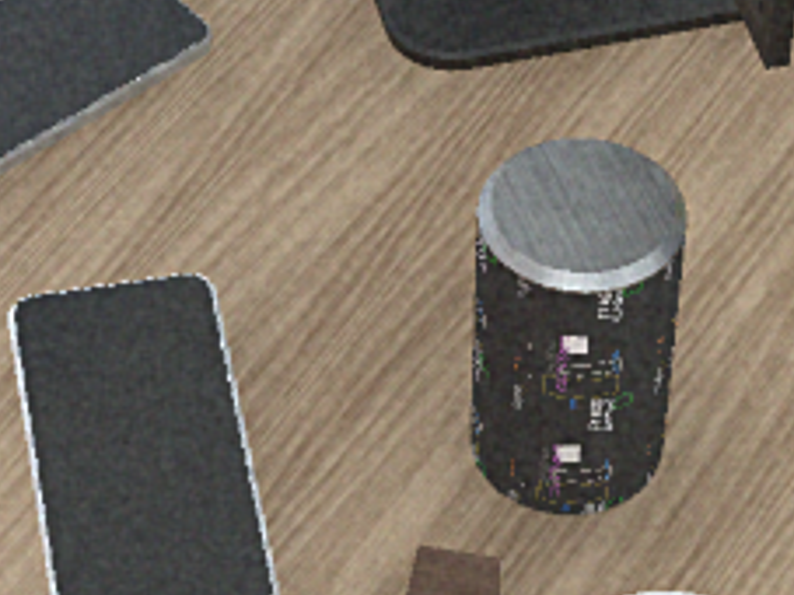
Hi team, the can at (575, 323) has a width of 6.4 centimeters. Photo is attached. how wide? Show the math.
Actual size = 6.4 cm (given)
No estimate is needed, so the answer is 6.4 cm.
